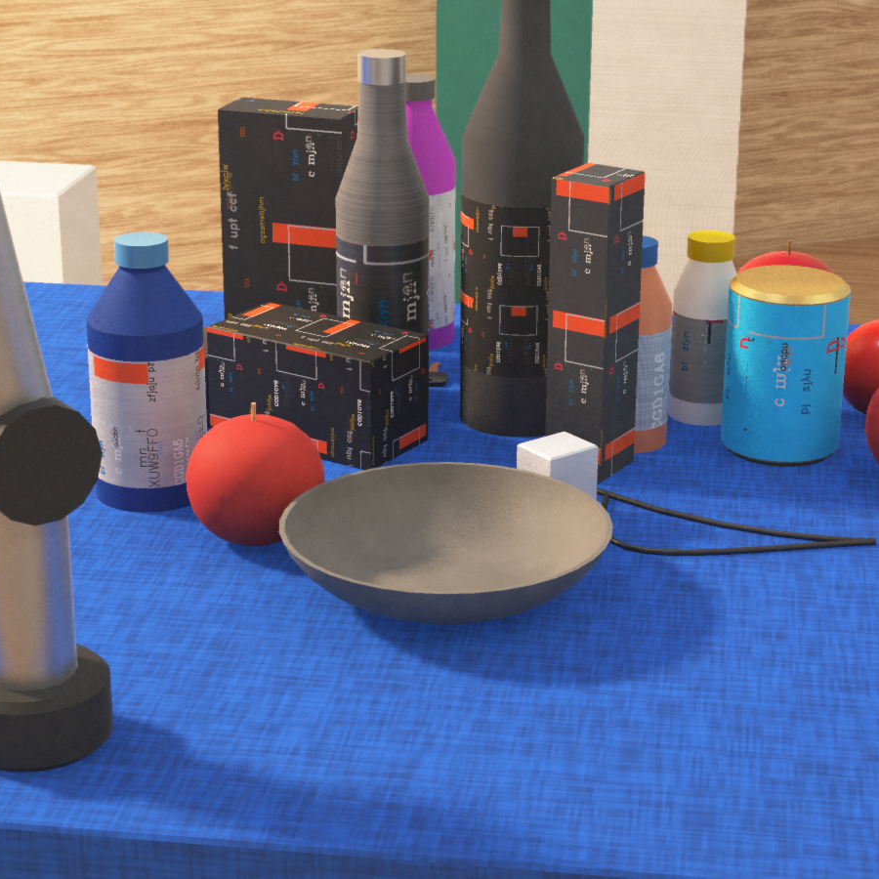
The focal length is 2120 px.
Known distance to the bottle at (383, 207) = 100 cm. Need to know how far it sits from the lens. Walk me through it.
Distance ≈ 100.0 cm (your figure)
No estimate is needed, so the answer is 100.0 cm.
